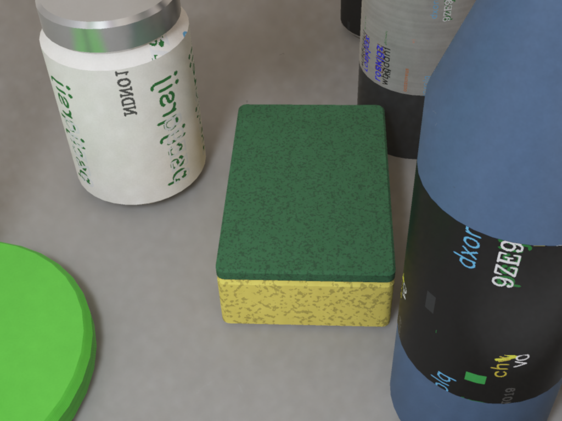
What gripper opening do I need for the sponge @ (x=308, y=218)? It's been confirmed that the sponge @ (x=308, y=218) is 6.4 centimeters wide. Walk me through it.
True span ≈ 6.4 cm (from the question)
No estimate is needed, so the answer is 6.4 cm.
